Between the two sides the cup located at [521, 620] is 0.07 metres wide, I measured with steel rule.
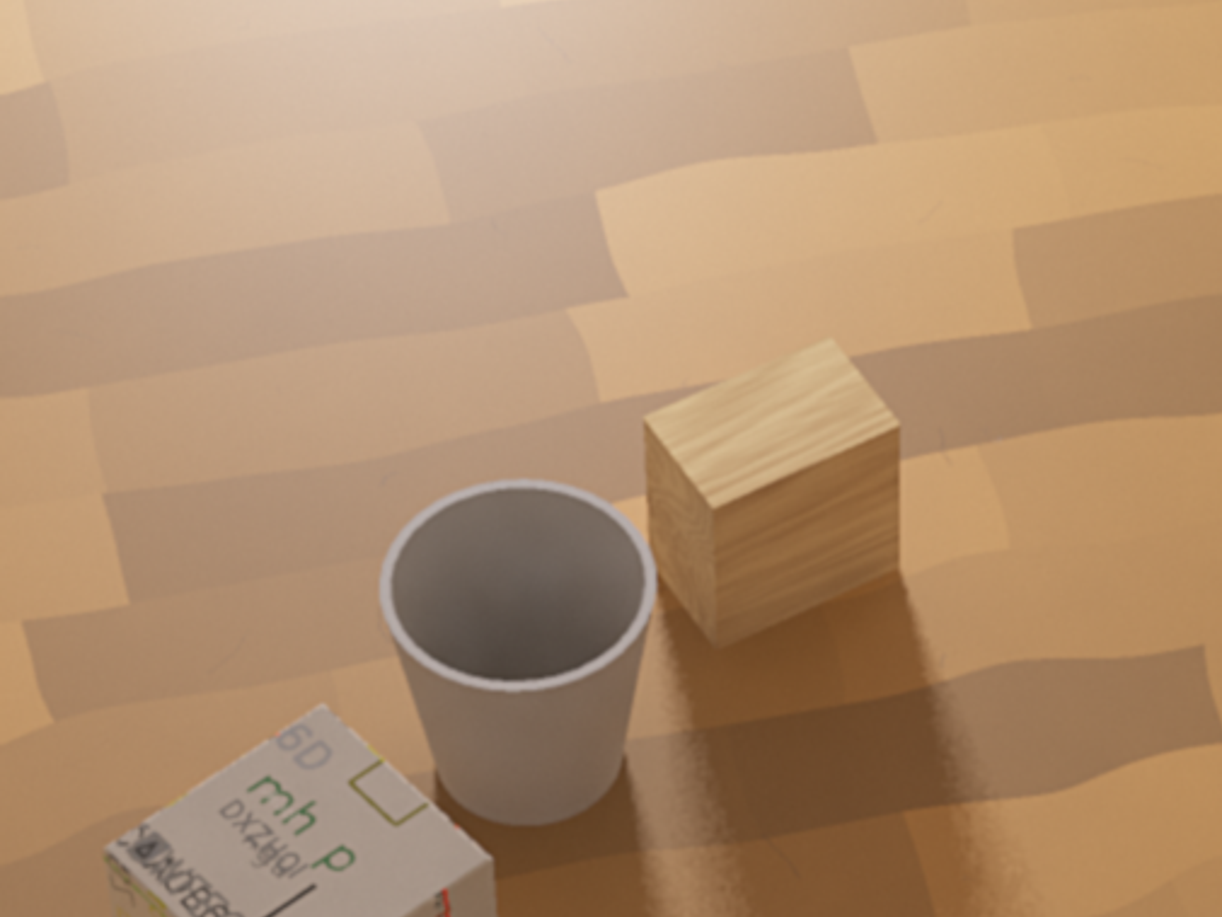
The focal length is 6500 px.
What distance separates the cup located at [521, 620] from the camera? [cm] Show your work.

Physical size = 7.0 cm, as given
Endpoints: (409, 688), (652, 607)
Size in pixels = √((652 − 409)² + (688 − 607)²) = 256 px
Distance = focal length × physical size ÷ size in pixels = 6500 × 7.0 ÷ 256 = 177.7 cm
